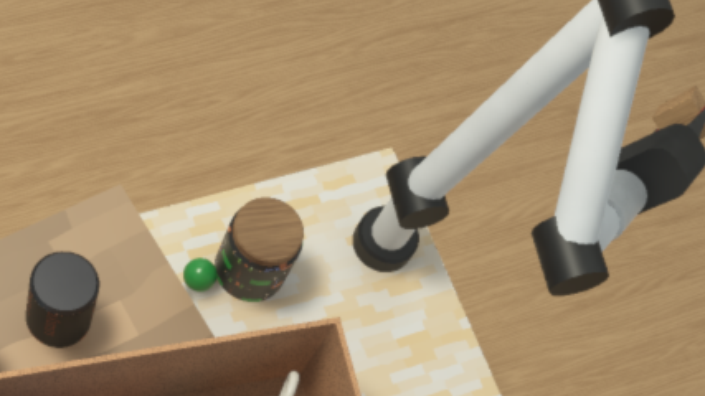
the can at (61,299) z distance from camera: 147 cm.
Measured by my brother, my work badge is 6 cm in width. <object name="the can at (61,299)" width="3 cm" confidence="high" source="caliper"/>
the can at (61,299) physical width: 3 cm.
